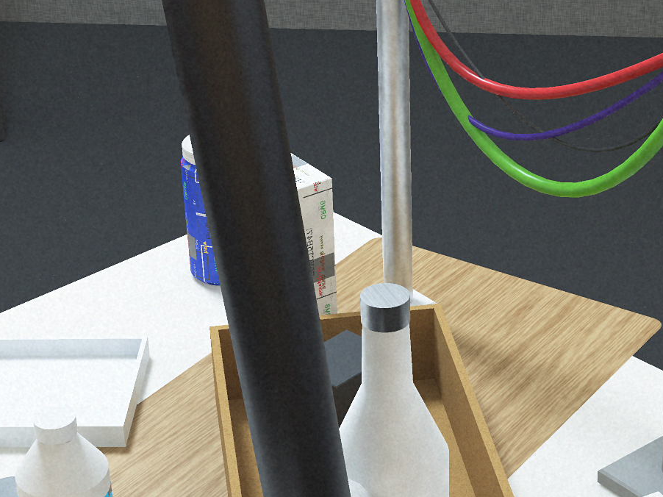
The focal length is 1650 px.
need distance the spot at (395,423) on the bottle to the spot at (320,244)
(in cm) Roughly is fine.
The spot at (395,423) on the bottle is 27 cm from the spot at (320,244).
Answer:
27 cm
